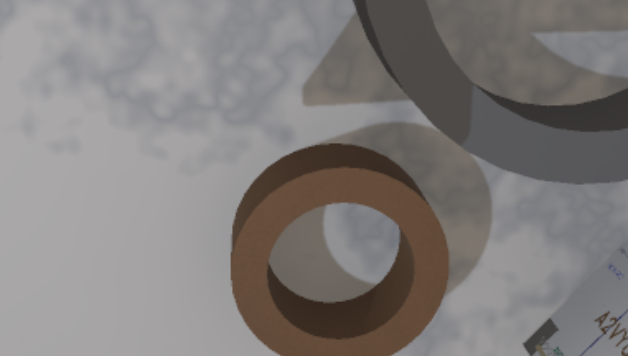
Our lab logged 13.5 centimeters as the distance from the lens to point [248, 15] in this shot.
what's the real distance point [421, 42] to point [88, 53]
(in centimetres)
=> 5.1 centimeters
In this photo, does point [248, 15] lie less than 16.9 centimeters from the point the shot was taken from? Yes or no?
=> Yes
